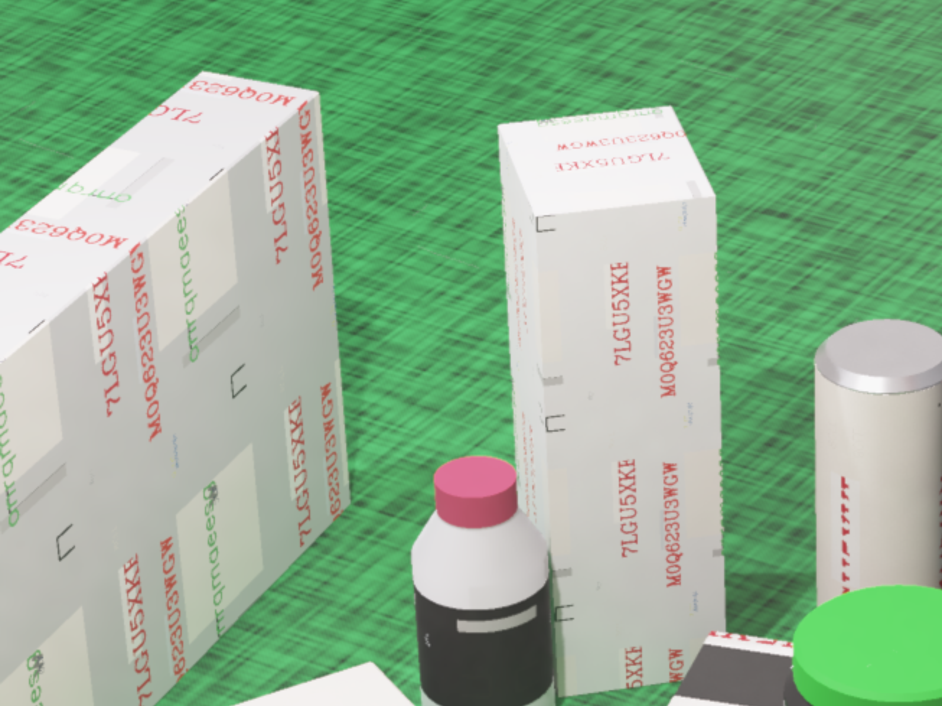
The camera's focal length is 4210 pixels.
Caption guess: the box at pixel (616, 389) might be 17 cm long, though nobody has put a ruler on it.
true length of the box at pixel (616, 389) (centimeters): 22
